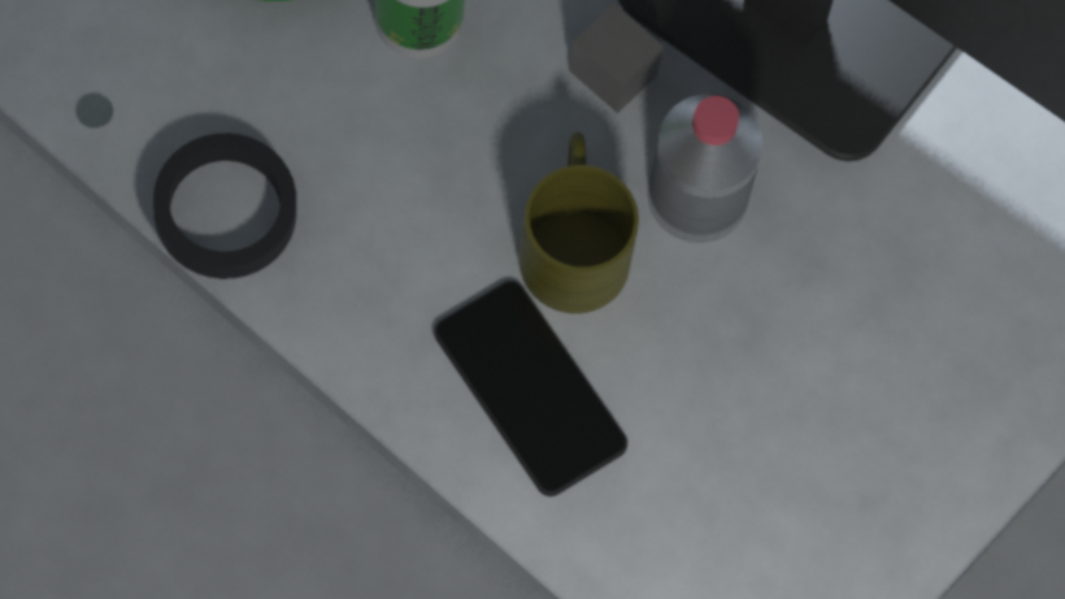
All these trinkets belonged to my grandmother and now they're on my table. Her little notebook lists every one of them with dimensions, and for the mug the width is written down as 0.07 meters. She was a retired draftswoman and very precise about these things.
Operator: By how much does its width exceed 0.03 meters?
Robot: 0.04 meters
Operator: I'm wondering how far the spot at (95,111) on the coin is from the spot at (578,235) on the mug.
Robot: 0.31 meters
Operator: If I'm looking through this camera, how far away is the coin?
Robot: 2.75 meters
